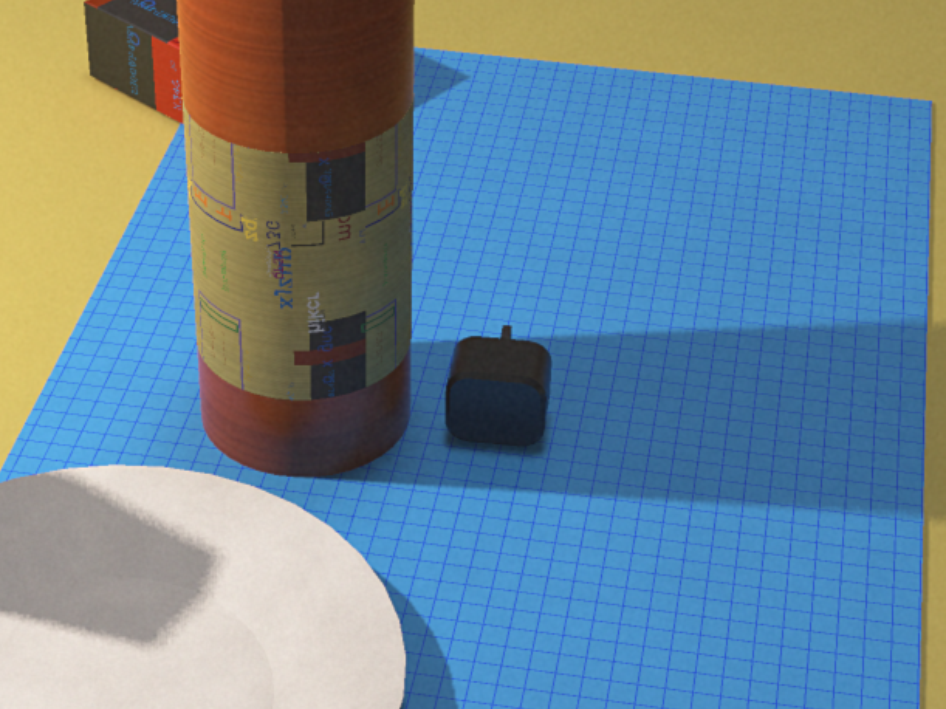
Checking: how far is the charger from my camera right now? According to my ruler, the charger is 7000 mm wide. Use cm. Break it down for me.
7000 mm can't be right, so I'll go by the picture.
Real span ≈ 4.1 cm
Opposite edges: (448, 379), (548, 389)
Span in pixels = √((548 - 448)² + (389 - 379)²) = 100 px
Focal length ≈ 2330 px
Depth = focal length × real span / span in pixels = 2330 × 4.1 / 100 = 95.5 cm
